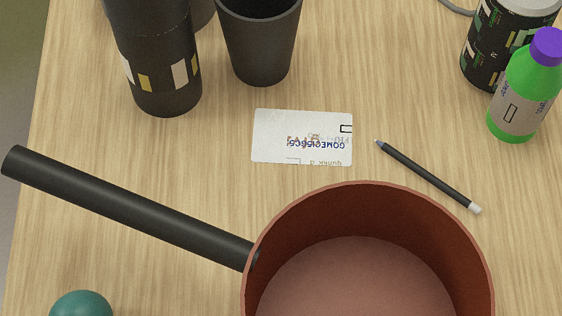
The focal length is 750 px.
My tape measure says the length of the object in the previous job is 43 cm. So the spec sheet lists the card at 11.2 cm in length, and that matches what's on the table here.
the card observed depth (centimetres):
86.7
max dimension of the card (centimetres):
11.2
